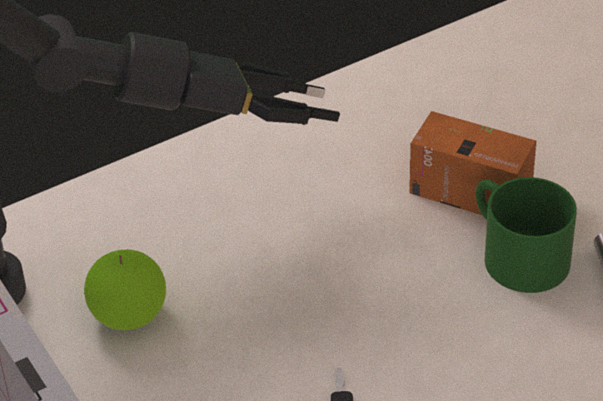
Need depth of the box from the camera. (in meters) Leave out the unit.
1.72

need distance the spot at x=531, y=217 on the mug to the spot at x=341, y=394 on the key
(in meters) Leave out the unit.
0.31

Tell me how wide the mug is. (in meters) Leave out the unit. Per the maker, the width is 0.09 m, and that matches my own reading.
0.09

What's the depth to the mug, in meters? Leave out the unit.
1.71

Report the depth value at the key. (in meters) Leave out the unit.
1.56

